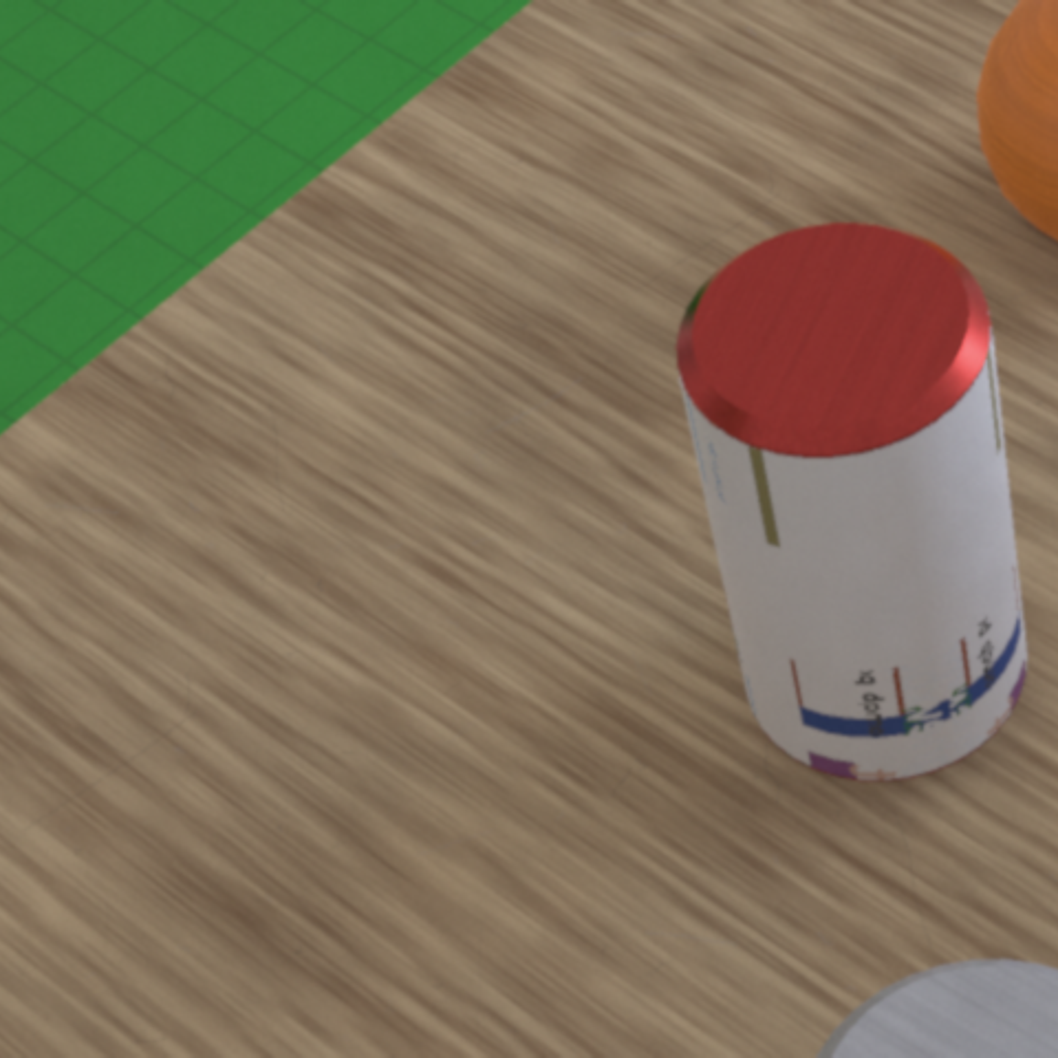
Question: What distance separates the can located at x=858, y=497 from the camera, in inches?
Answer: ~27.5 in

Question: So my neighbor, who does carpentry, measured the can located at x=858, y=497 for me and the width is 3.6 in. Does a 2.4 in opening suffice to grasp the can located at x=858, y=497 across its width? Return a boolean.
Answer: false

